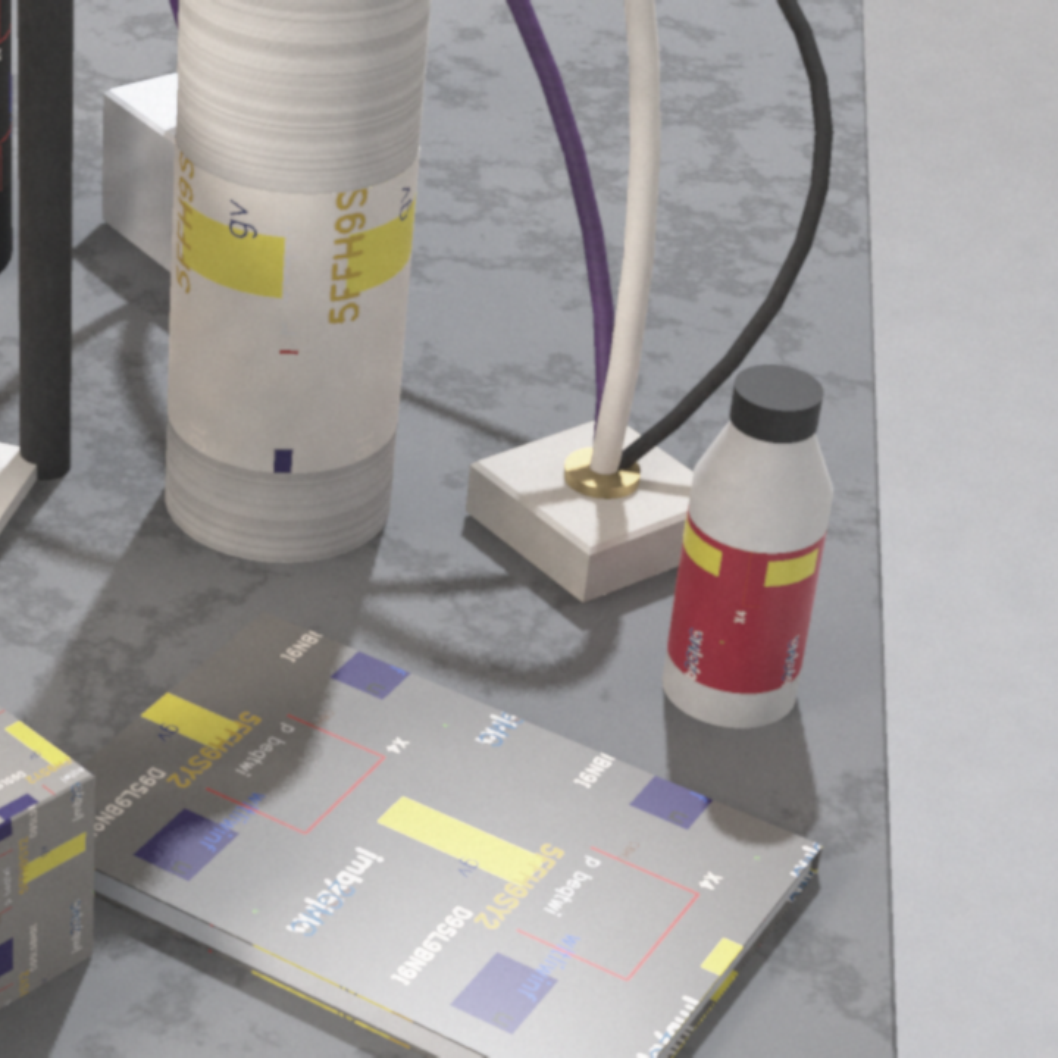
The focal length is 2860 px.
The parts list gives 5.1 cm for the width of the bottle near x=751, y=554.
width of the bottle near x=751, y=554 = 5.1 cm
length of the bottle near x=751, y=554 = 14.3 cm
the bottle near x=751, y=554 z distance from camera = 105.8 cm
